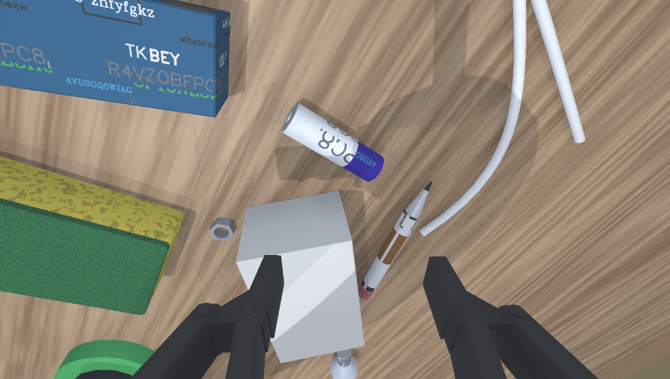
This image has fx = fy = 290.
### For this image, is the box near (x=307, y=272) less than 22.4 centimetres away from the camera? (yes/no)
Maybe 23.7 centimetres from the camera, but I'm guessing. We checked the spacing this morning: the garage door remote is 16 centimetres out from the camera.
yes

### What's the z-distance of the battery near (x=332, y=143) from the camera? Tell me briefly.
18.4 centimetres, roughly.

